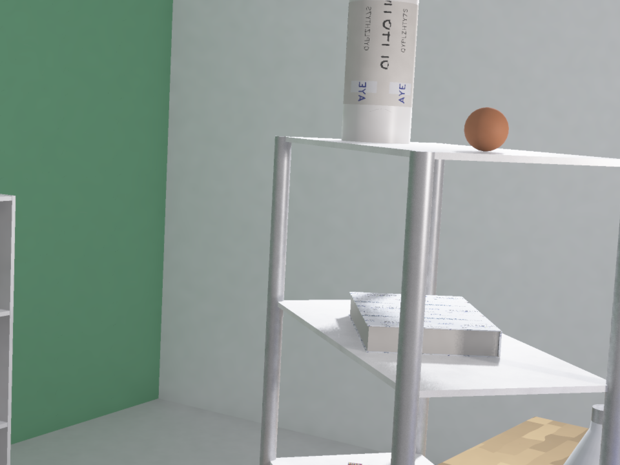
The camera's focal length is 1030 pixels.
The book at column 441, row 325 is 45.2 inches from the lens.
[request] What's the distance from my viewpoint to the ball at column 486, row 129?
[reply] It's 41.6 inches away.
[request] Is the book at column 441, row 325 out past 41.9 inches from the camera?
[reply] yep
